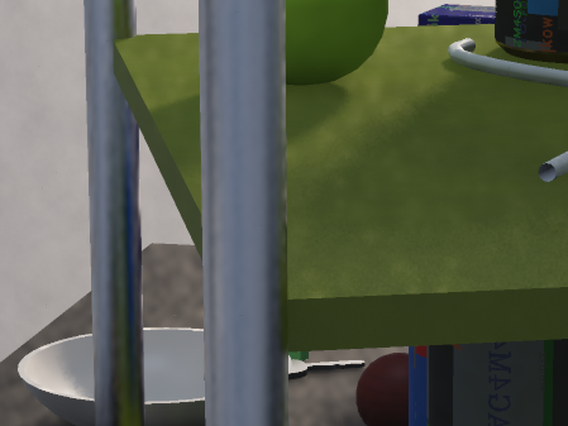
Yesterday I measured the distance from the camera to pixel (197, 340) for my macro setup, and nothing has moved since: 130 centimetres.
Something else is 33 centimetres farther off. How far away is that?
163 centimetres
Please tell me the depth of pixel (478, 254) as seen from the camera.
74.1 centimetres
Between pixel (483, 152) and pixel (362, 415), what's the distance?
35.3 centimetres
